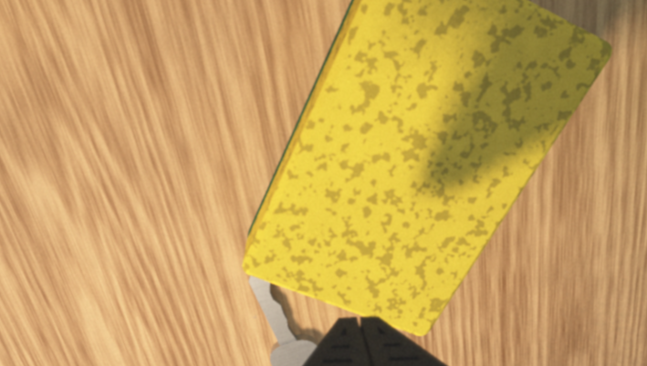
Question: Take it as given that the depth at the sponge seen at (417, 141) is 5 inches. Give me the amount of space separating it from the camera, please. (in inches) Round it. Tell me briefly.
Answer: 5 inches.

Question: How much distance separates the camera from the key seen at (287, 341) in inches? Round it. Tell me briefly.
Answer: 7 inches from the camera.

